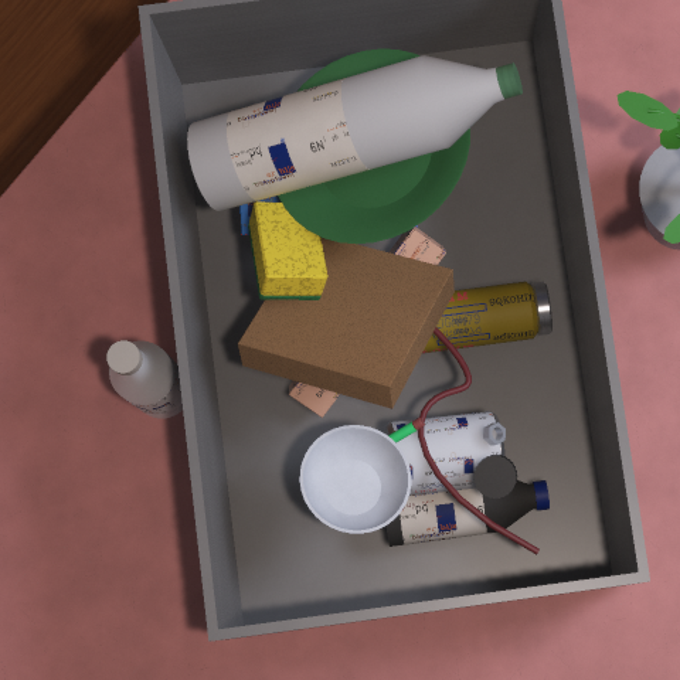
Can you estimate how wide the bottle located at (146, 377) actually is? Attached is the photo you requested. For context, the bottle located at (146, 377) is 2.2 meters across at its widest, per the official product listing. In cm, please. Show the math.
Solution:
2.2 meters can't be right, so I'll go by the picture.
Distance ≈ 162.8 cm
Edge pixels: (112, 382), (178, 375)
Apparent size = √((178 − 112)² + (382 − 375)²) = 66 px
Focal length ≈ 1700 px
Real size = distance × apparent size ÷ focal length = 162.8 × 66 ÷ 1700 = 6.3 cm
